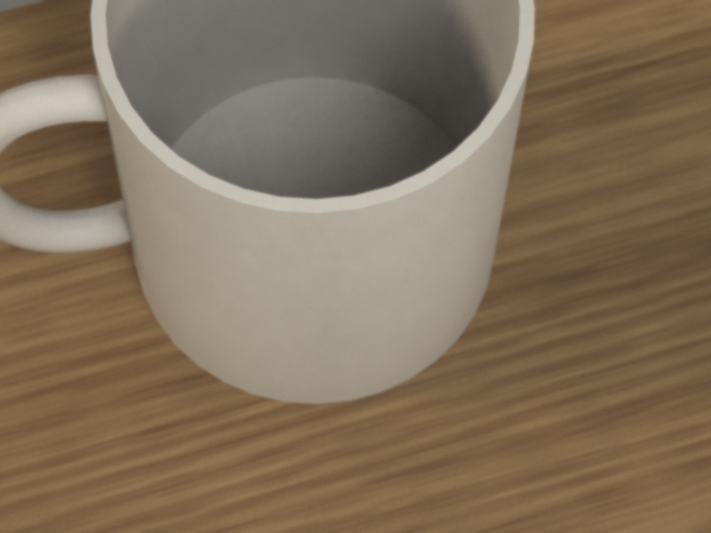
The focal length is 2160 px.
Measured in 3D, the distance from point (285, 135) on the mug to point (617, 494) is 12.3 centimetres.
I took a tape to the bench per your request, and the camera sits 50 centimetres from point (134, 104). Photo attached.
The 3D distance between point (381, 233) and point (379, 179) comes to 10.8 centimetres.
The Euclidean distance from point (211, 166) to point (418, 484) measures 9.7 centimetres.
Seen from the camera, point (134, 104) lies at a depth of 50 centimetres.
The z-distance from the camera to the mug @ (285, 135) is 55.2 centimetres.
